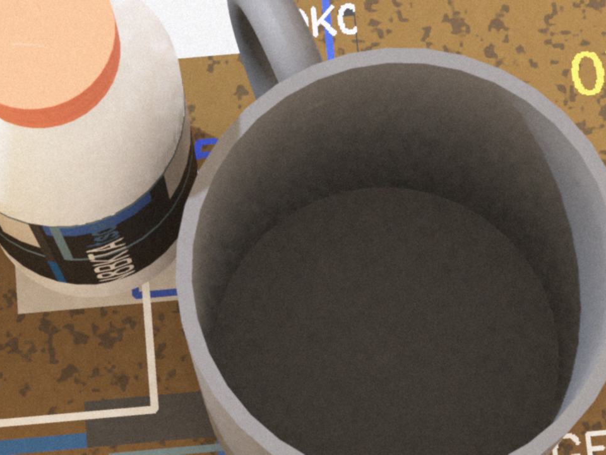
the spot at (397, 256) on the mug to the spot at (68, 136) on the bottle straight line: 0.121 m
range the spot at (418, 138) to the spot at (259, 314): 0.064 m
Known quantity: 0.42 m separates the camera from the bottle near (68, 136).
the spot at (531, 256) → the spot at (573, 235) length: 0.051 m
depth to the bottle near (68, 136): 0.42 m
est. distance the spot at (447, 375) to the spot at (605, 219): 0.097 m
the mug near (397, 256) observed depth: 0.517 m
